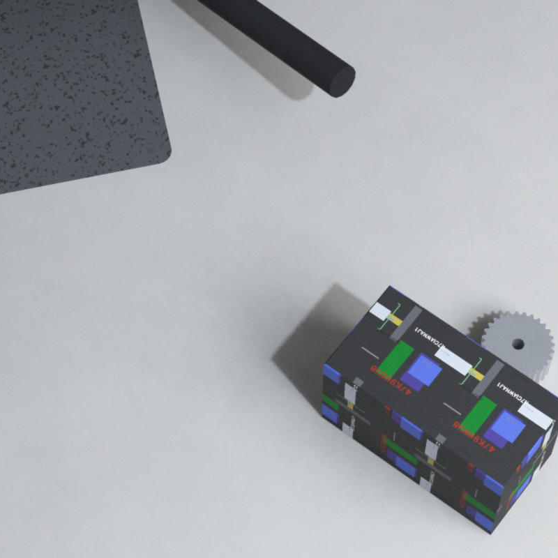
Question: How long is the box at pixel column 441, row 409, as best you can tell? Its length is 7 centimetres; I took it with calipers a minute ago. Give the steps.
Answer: Physical span ≈ 7.0 cm (as stated)
So the length is 7.0 cm.
